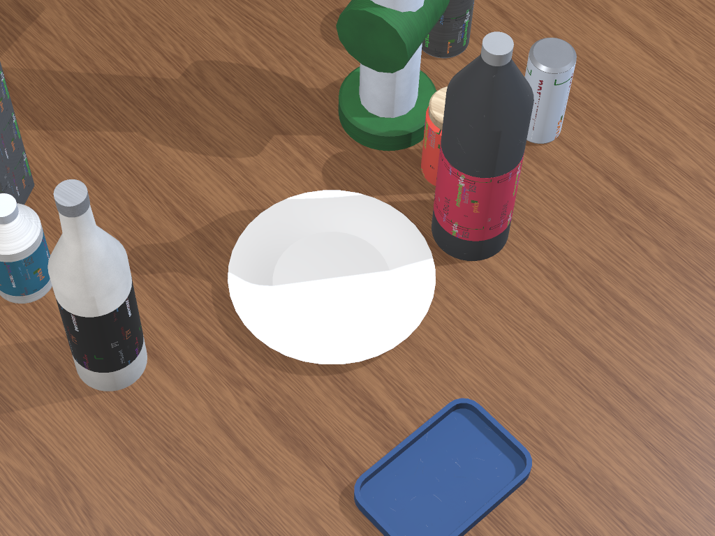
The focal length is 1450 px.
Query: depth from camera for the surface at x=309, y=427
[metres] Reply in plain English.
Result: Depth: 1.5 metres.
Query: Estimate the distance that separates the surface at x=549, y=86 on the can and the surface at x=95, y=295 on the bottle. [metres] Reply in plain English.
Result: Estimated: 0.58 metres.
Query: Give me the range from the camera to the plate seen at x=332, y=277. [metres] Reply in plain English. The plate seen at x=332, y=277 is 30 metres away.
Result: About 1.6 metres, going by the photo. Is 30 metres a typo?
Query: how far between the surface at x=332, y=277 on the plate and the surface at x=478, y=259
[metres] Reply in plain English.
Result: Roughly 0.17 metres in a straight line.
